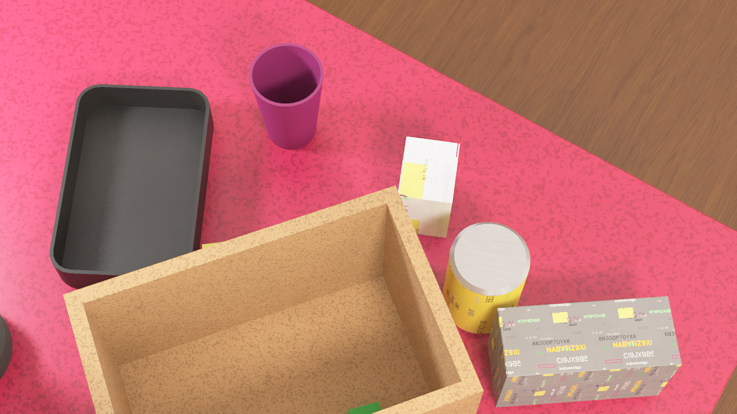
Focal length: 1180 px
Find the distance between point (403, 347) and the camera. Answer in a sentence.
Its depth is about 115.5 centimetres.
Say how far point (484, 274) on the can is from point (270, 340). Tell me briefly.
~22.8 centimetres
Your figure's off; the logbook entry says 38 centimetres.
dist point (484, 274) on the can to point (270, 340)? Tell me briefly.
38 centimetres
